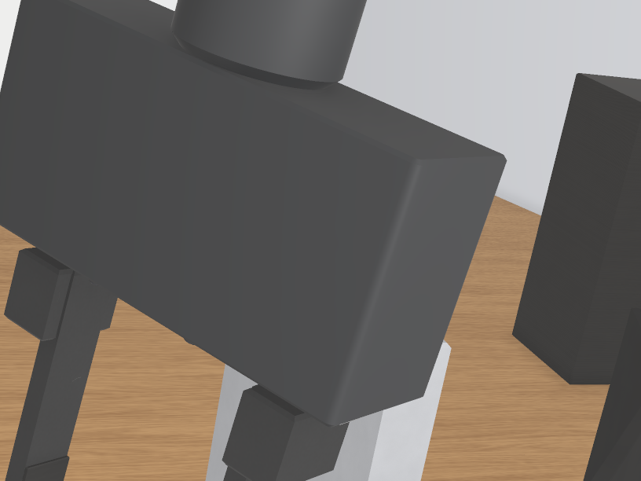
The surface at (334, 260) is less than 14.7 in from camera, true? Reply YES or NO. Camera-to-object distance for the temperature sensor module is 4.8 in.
YES
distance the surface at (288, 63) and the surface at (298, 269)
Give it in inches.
1.9
